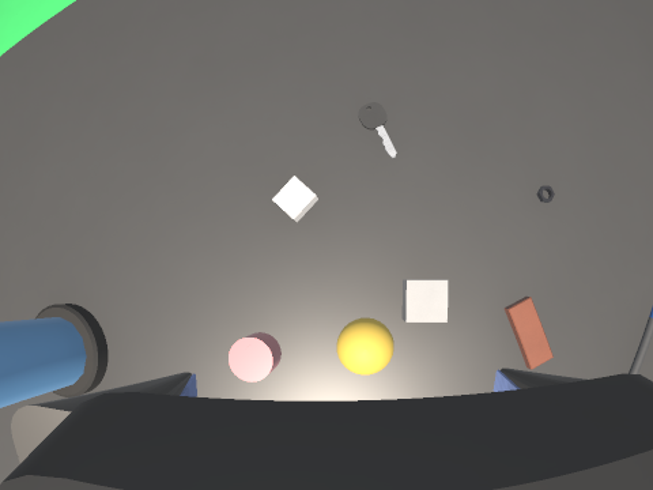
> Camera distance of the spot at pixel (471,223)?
Approx. 33.2 centimetres.
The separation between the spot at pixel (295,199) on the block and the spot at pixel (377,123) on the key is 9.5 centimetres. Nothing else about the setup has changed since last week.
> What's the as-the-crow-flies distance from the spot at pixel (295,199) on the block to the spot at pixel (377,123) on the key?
9.5 centimetres.
